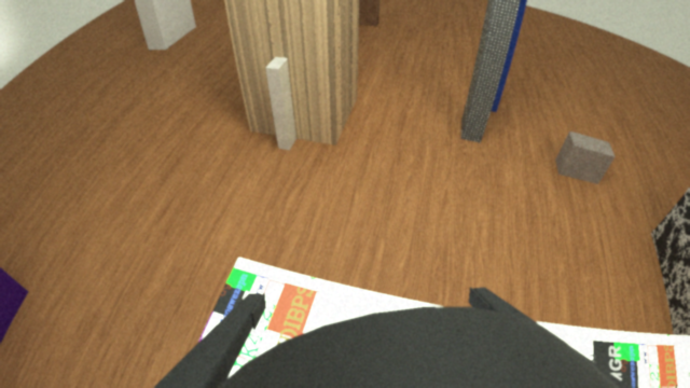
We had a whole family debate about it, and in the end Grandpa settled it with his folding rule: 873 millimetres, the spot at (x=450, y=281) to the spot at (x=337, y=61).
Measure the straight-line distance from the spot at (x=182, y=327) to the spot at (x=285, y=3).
~1106 millimetres
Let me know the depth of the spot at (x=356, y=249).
~1166 millimetres
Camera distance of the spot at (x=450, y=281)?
~1079 millimetres
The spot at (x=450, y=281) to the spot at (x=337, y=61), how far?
873 millimetres
